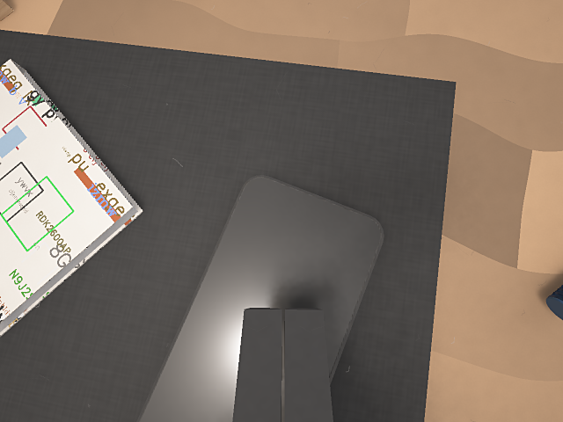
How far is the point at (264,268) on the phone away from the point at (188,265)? About 41 mm.
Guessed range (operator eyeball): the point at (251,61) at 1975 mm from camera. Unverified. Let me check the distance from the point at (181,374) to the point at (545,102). About 231 mm.
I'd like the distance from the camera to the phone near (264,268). About 165 mm.
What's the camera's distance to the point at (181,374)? About 158 mm.
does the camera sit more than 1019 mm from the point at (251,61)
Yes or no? No.
